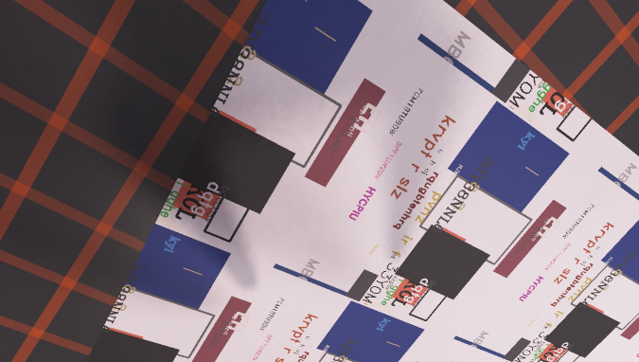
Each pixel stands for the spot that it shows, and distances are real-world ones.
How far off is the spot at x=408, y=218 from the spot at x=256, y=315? Approx. 0.073 m
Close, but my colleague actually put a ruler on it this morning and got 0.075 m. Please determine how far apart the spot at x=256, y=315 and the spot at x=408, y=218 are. 0.075 m
